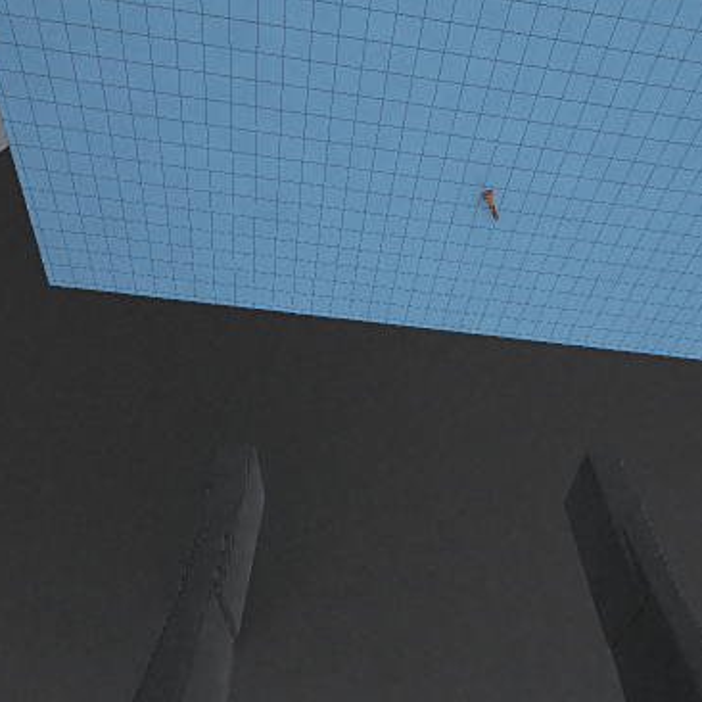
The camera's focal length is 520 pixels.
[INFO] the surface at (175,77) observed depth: 26.9 cm
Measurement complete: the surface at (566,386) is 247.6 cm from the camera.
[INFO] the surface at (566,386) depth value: 247.6 cm
